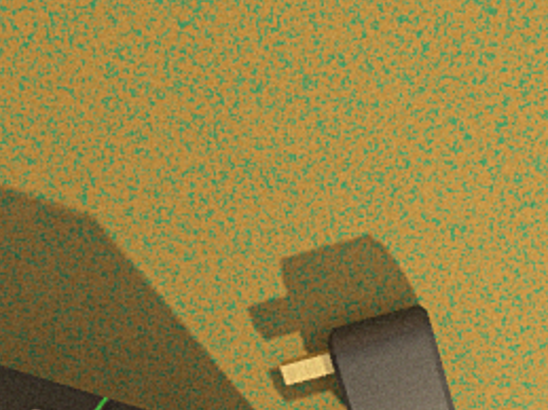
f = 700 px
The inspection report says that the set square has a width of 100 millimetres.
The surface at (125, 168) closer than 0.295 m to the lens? yes
